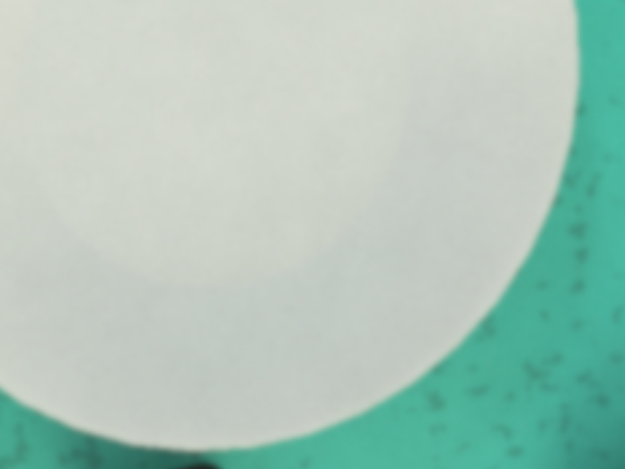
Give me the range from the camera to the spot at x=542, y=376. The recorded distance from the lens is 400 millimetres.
400 millimetres.
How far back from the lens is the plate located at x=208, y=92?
333 millimetres.
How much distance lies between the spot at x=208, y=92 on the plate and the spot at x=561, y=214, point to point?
133 millimetres.
